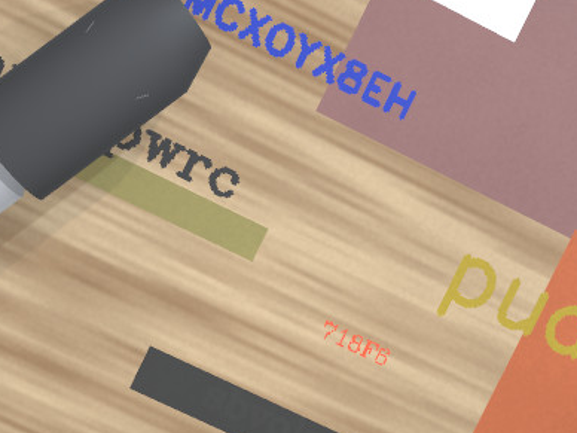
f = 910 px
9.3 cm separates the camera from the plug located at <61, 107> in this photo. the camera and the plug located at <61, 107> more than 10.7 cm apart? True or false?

False

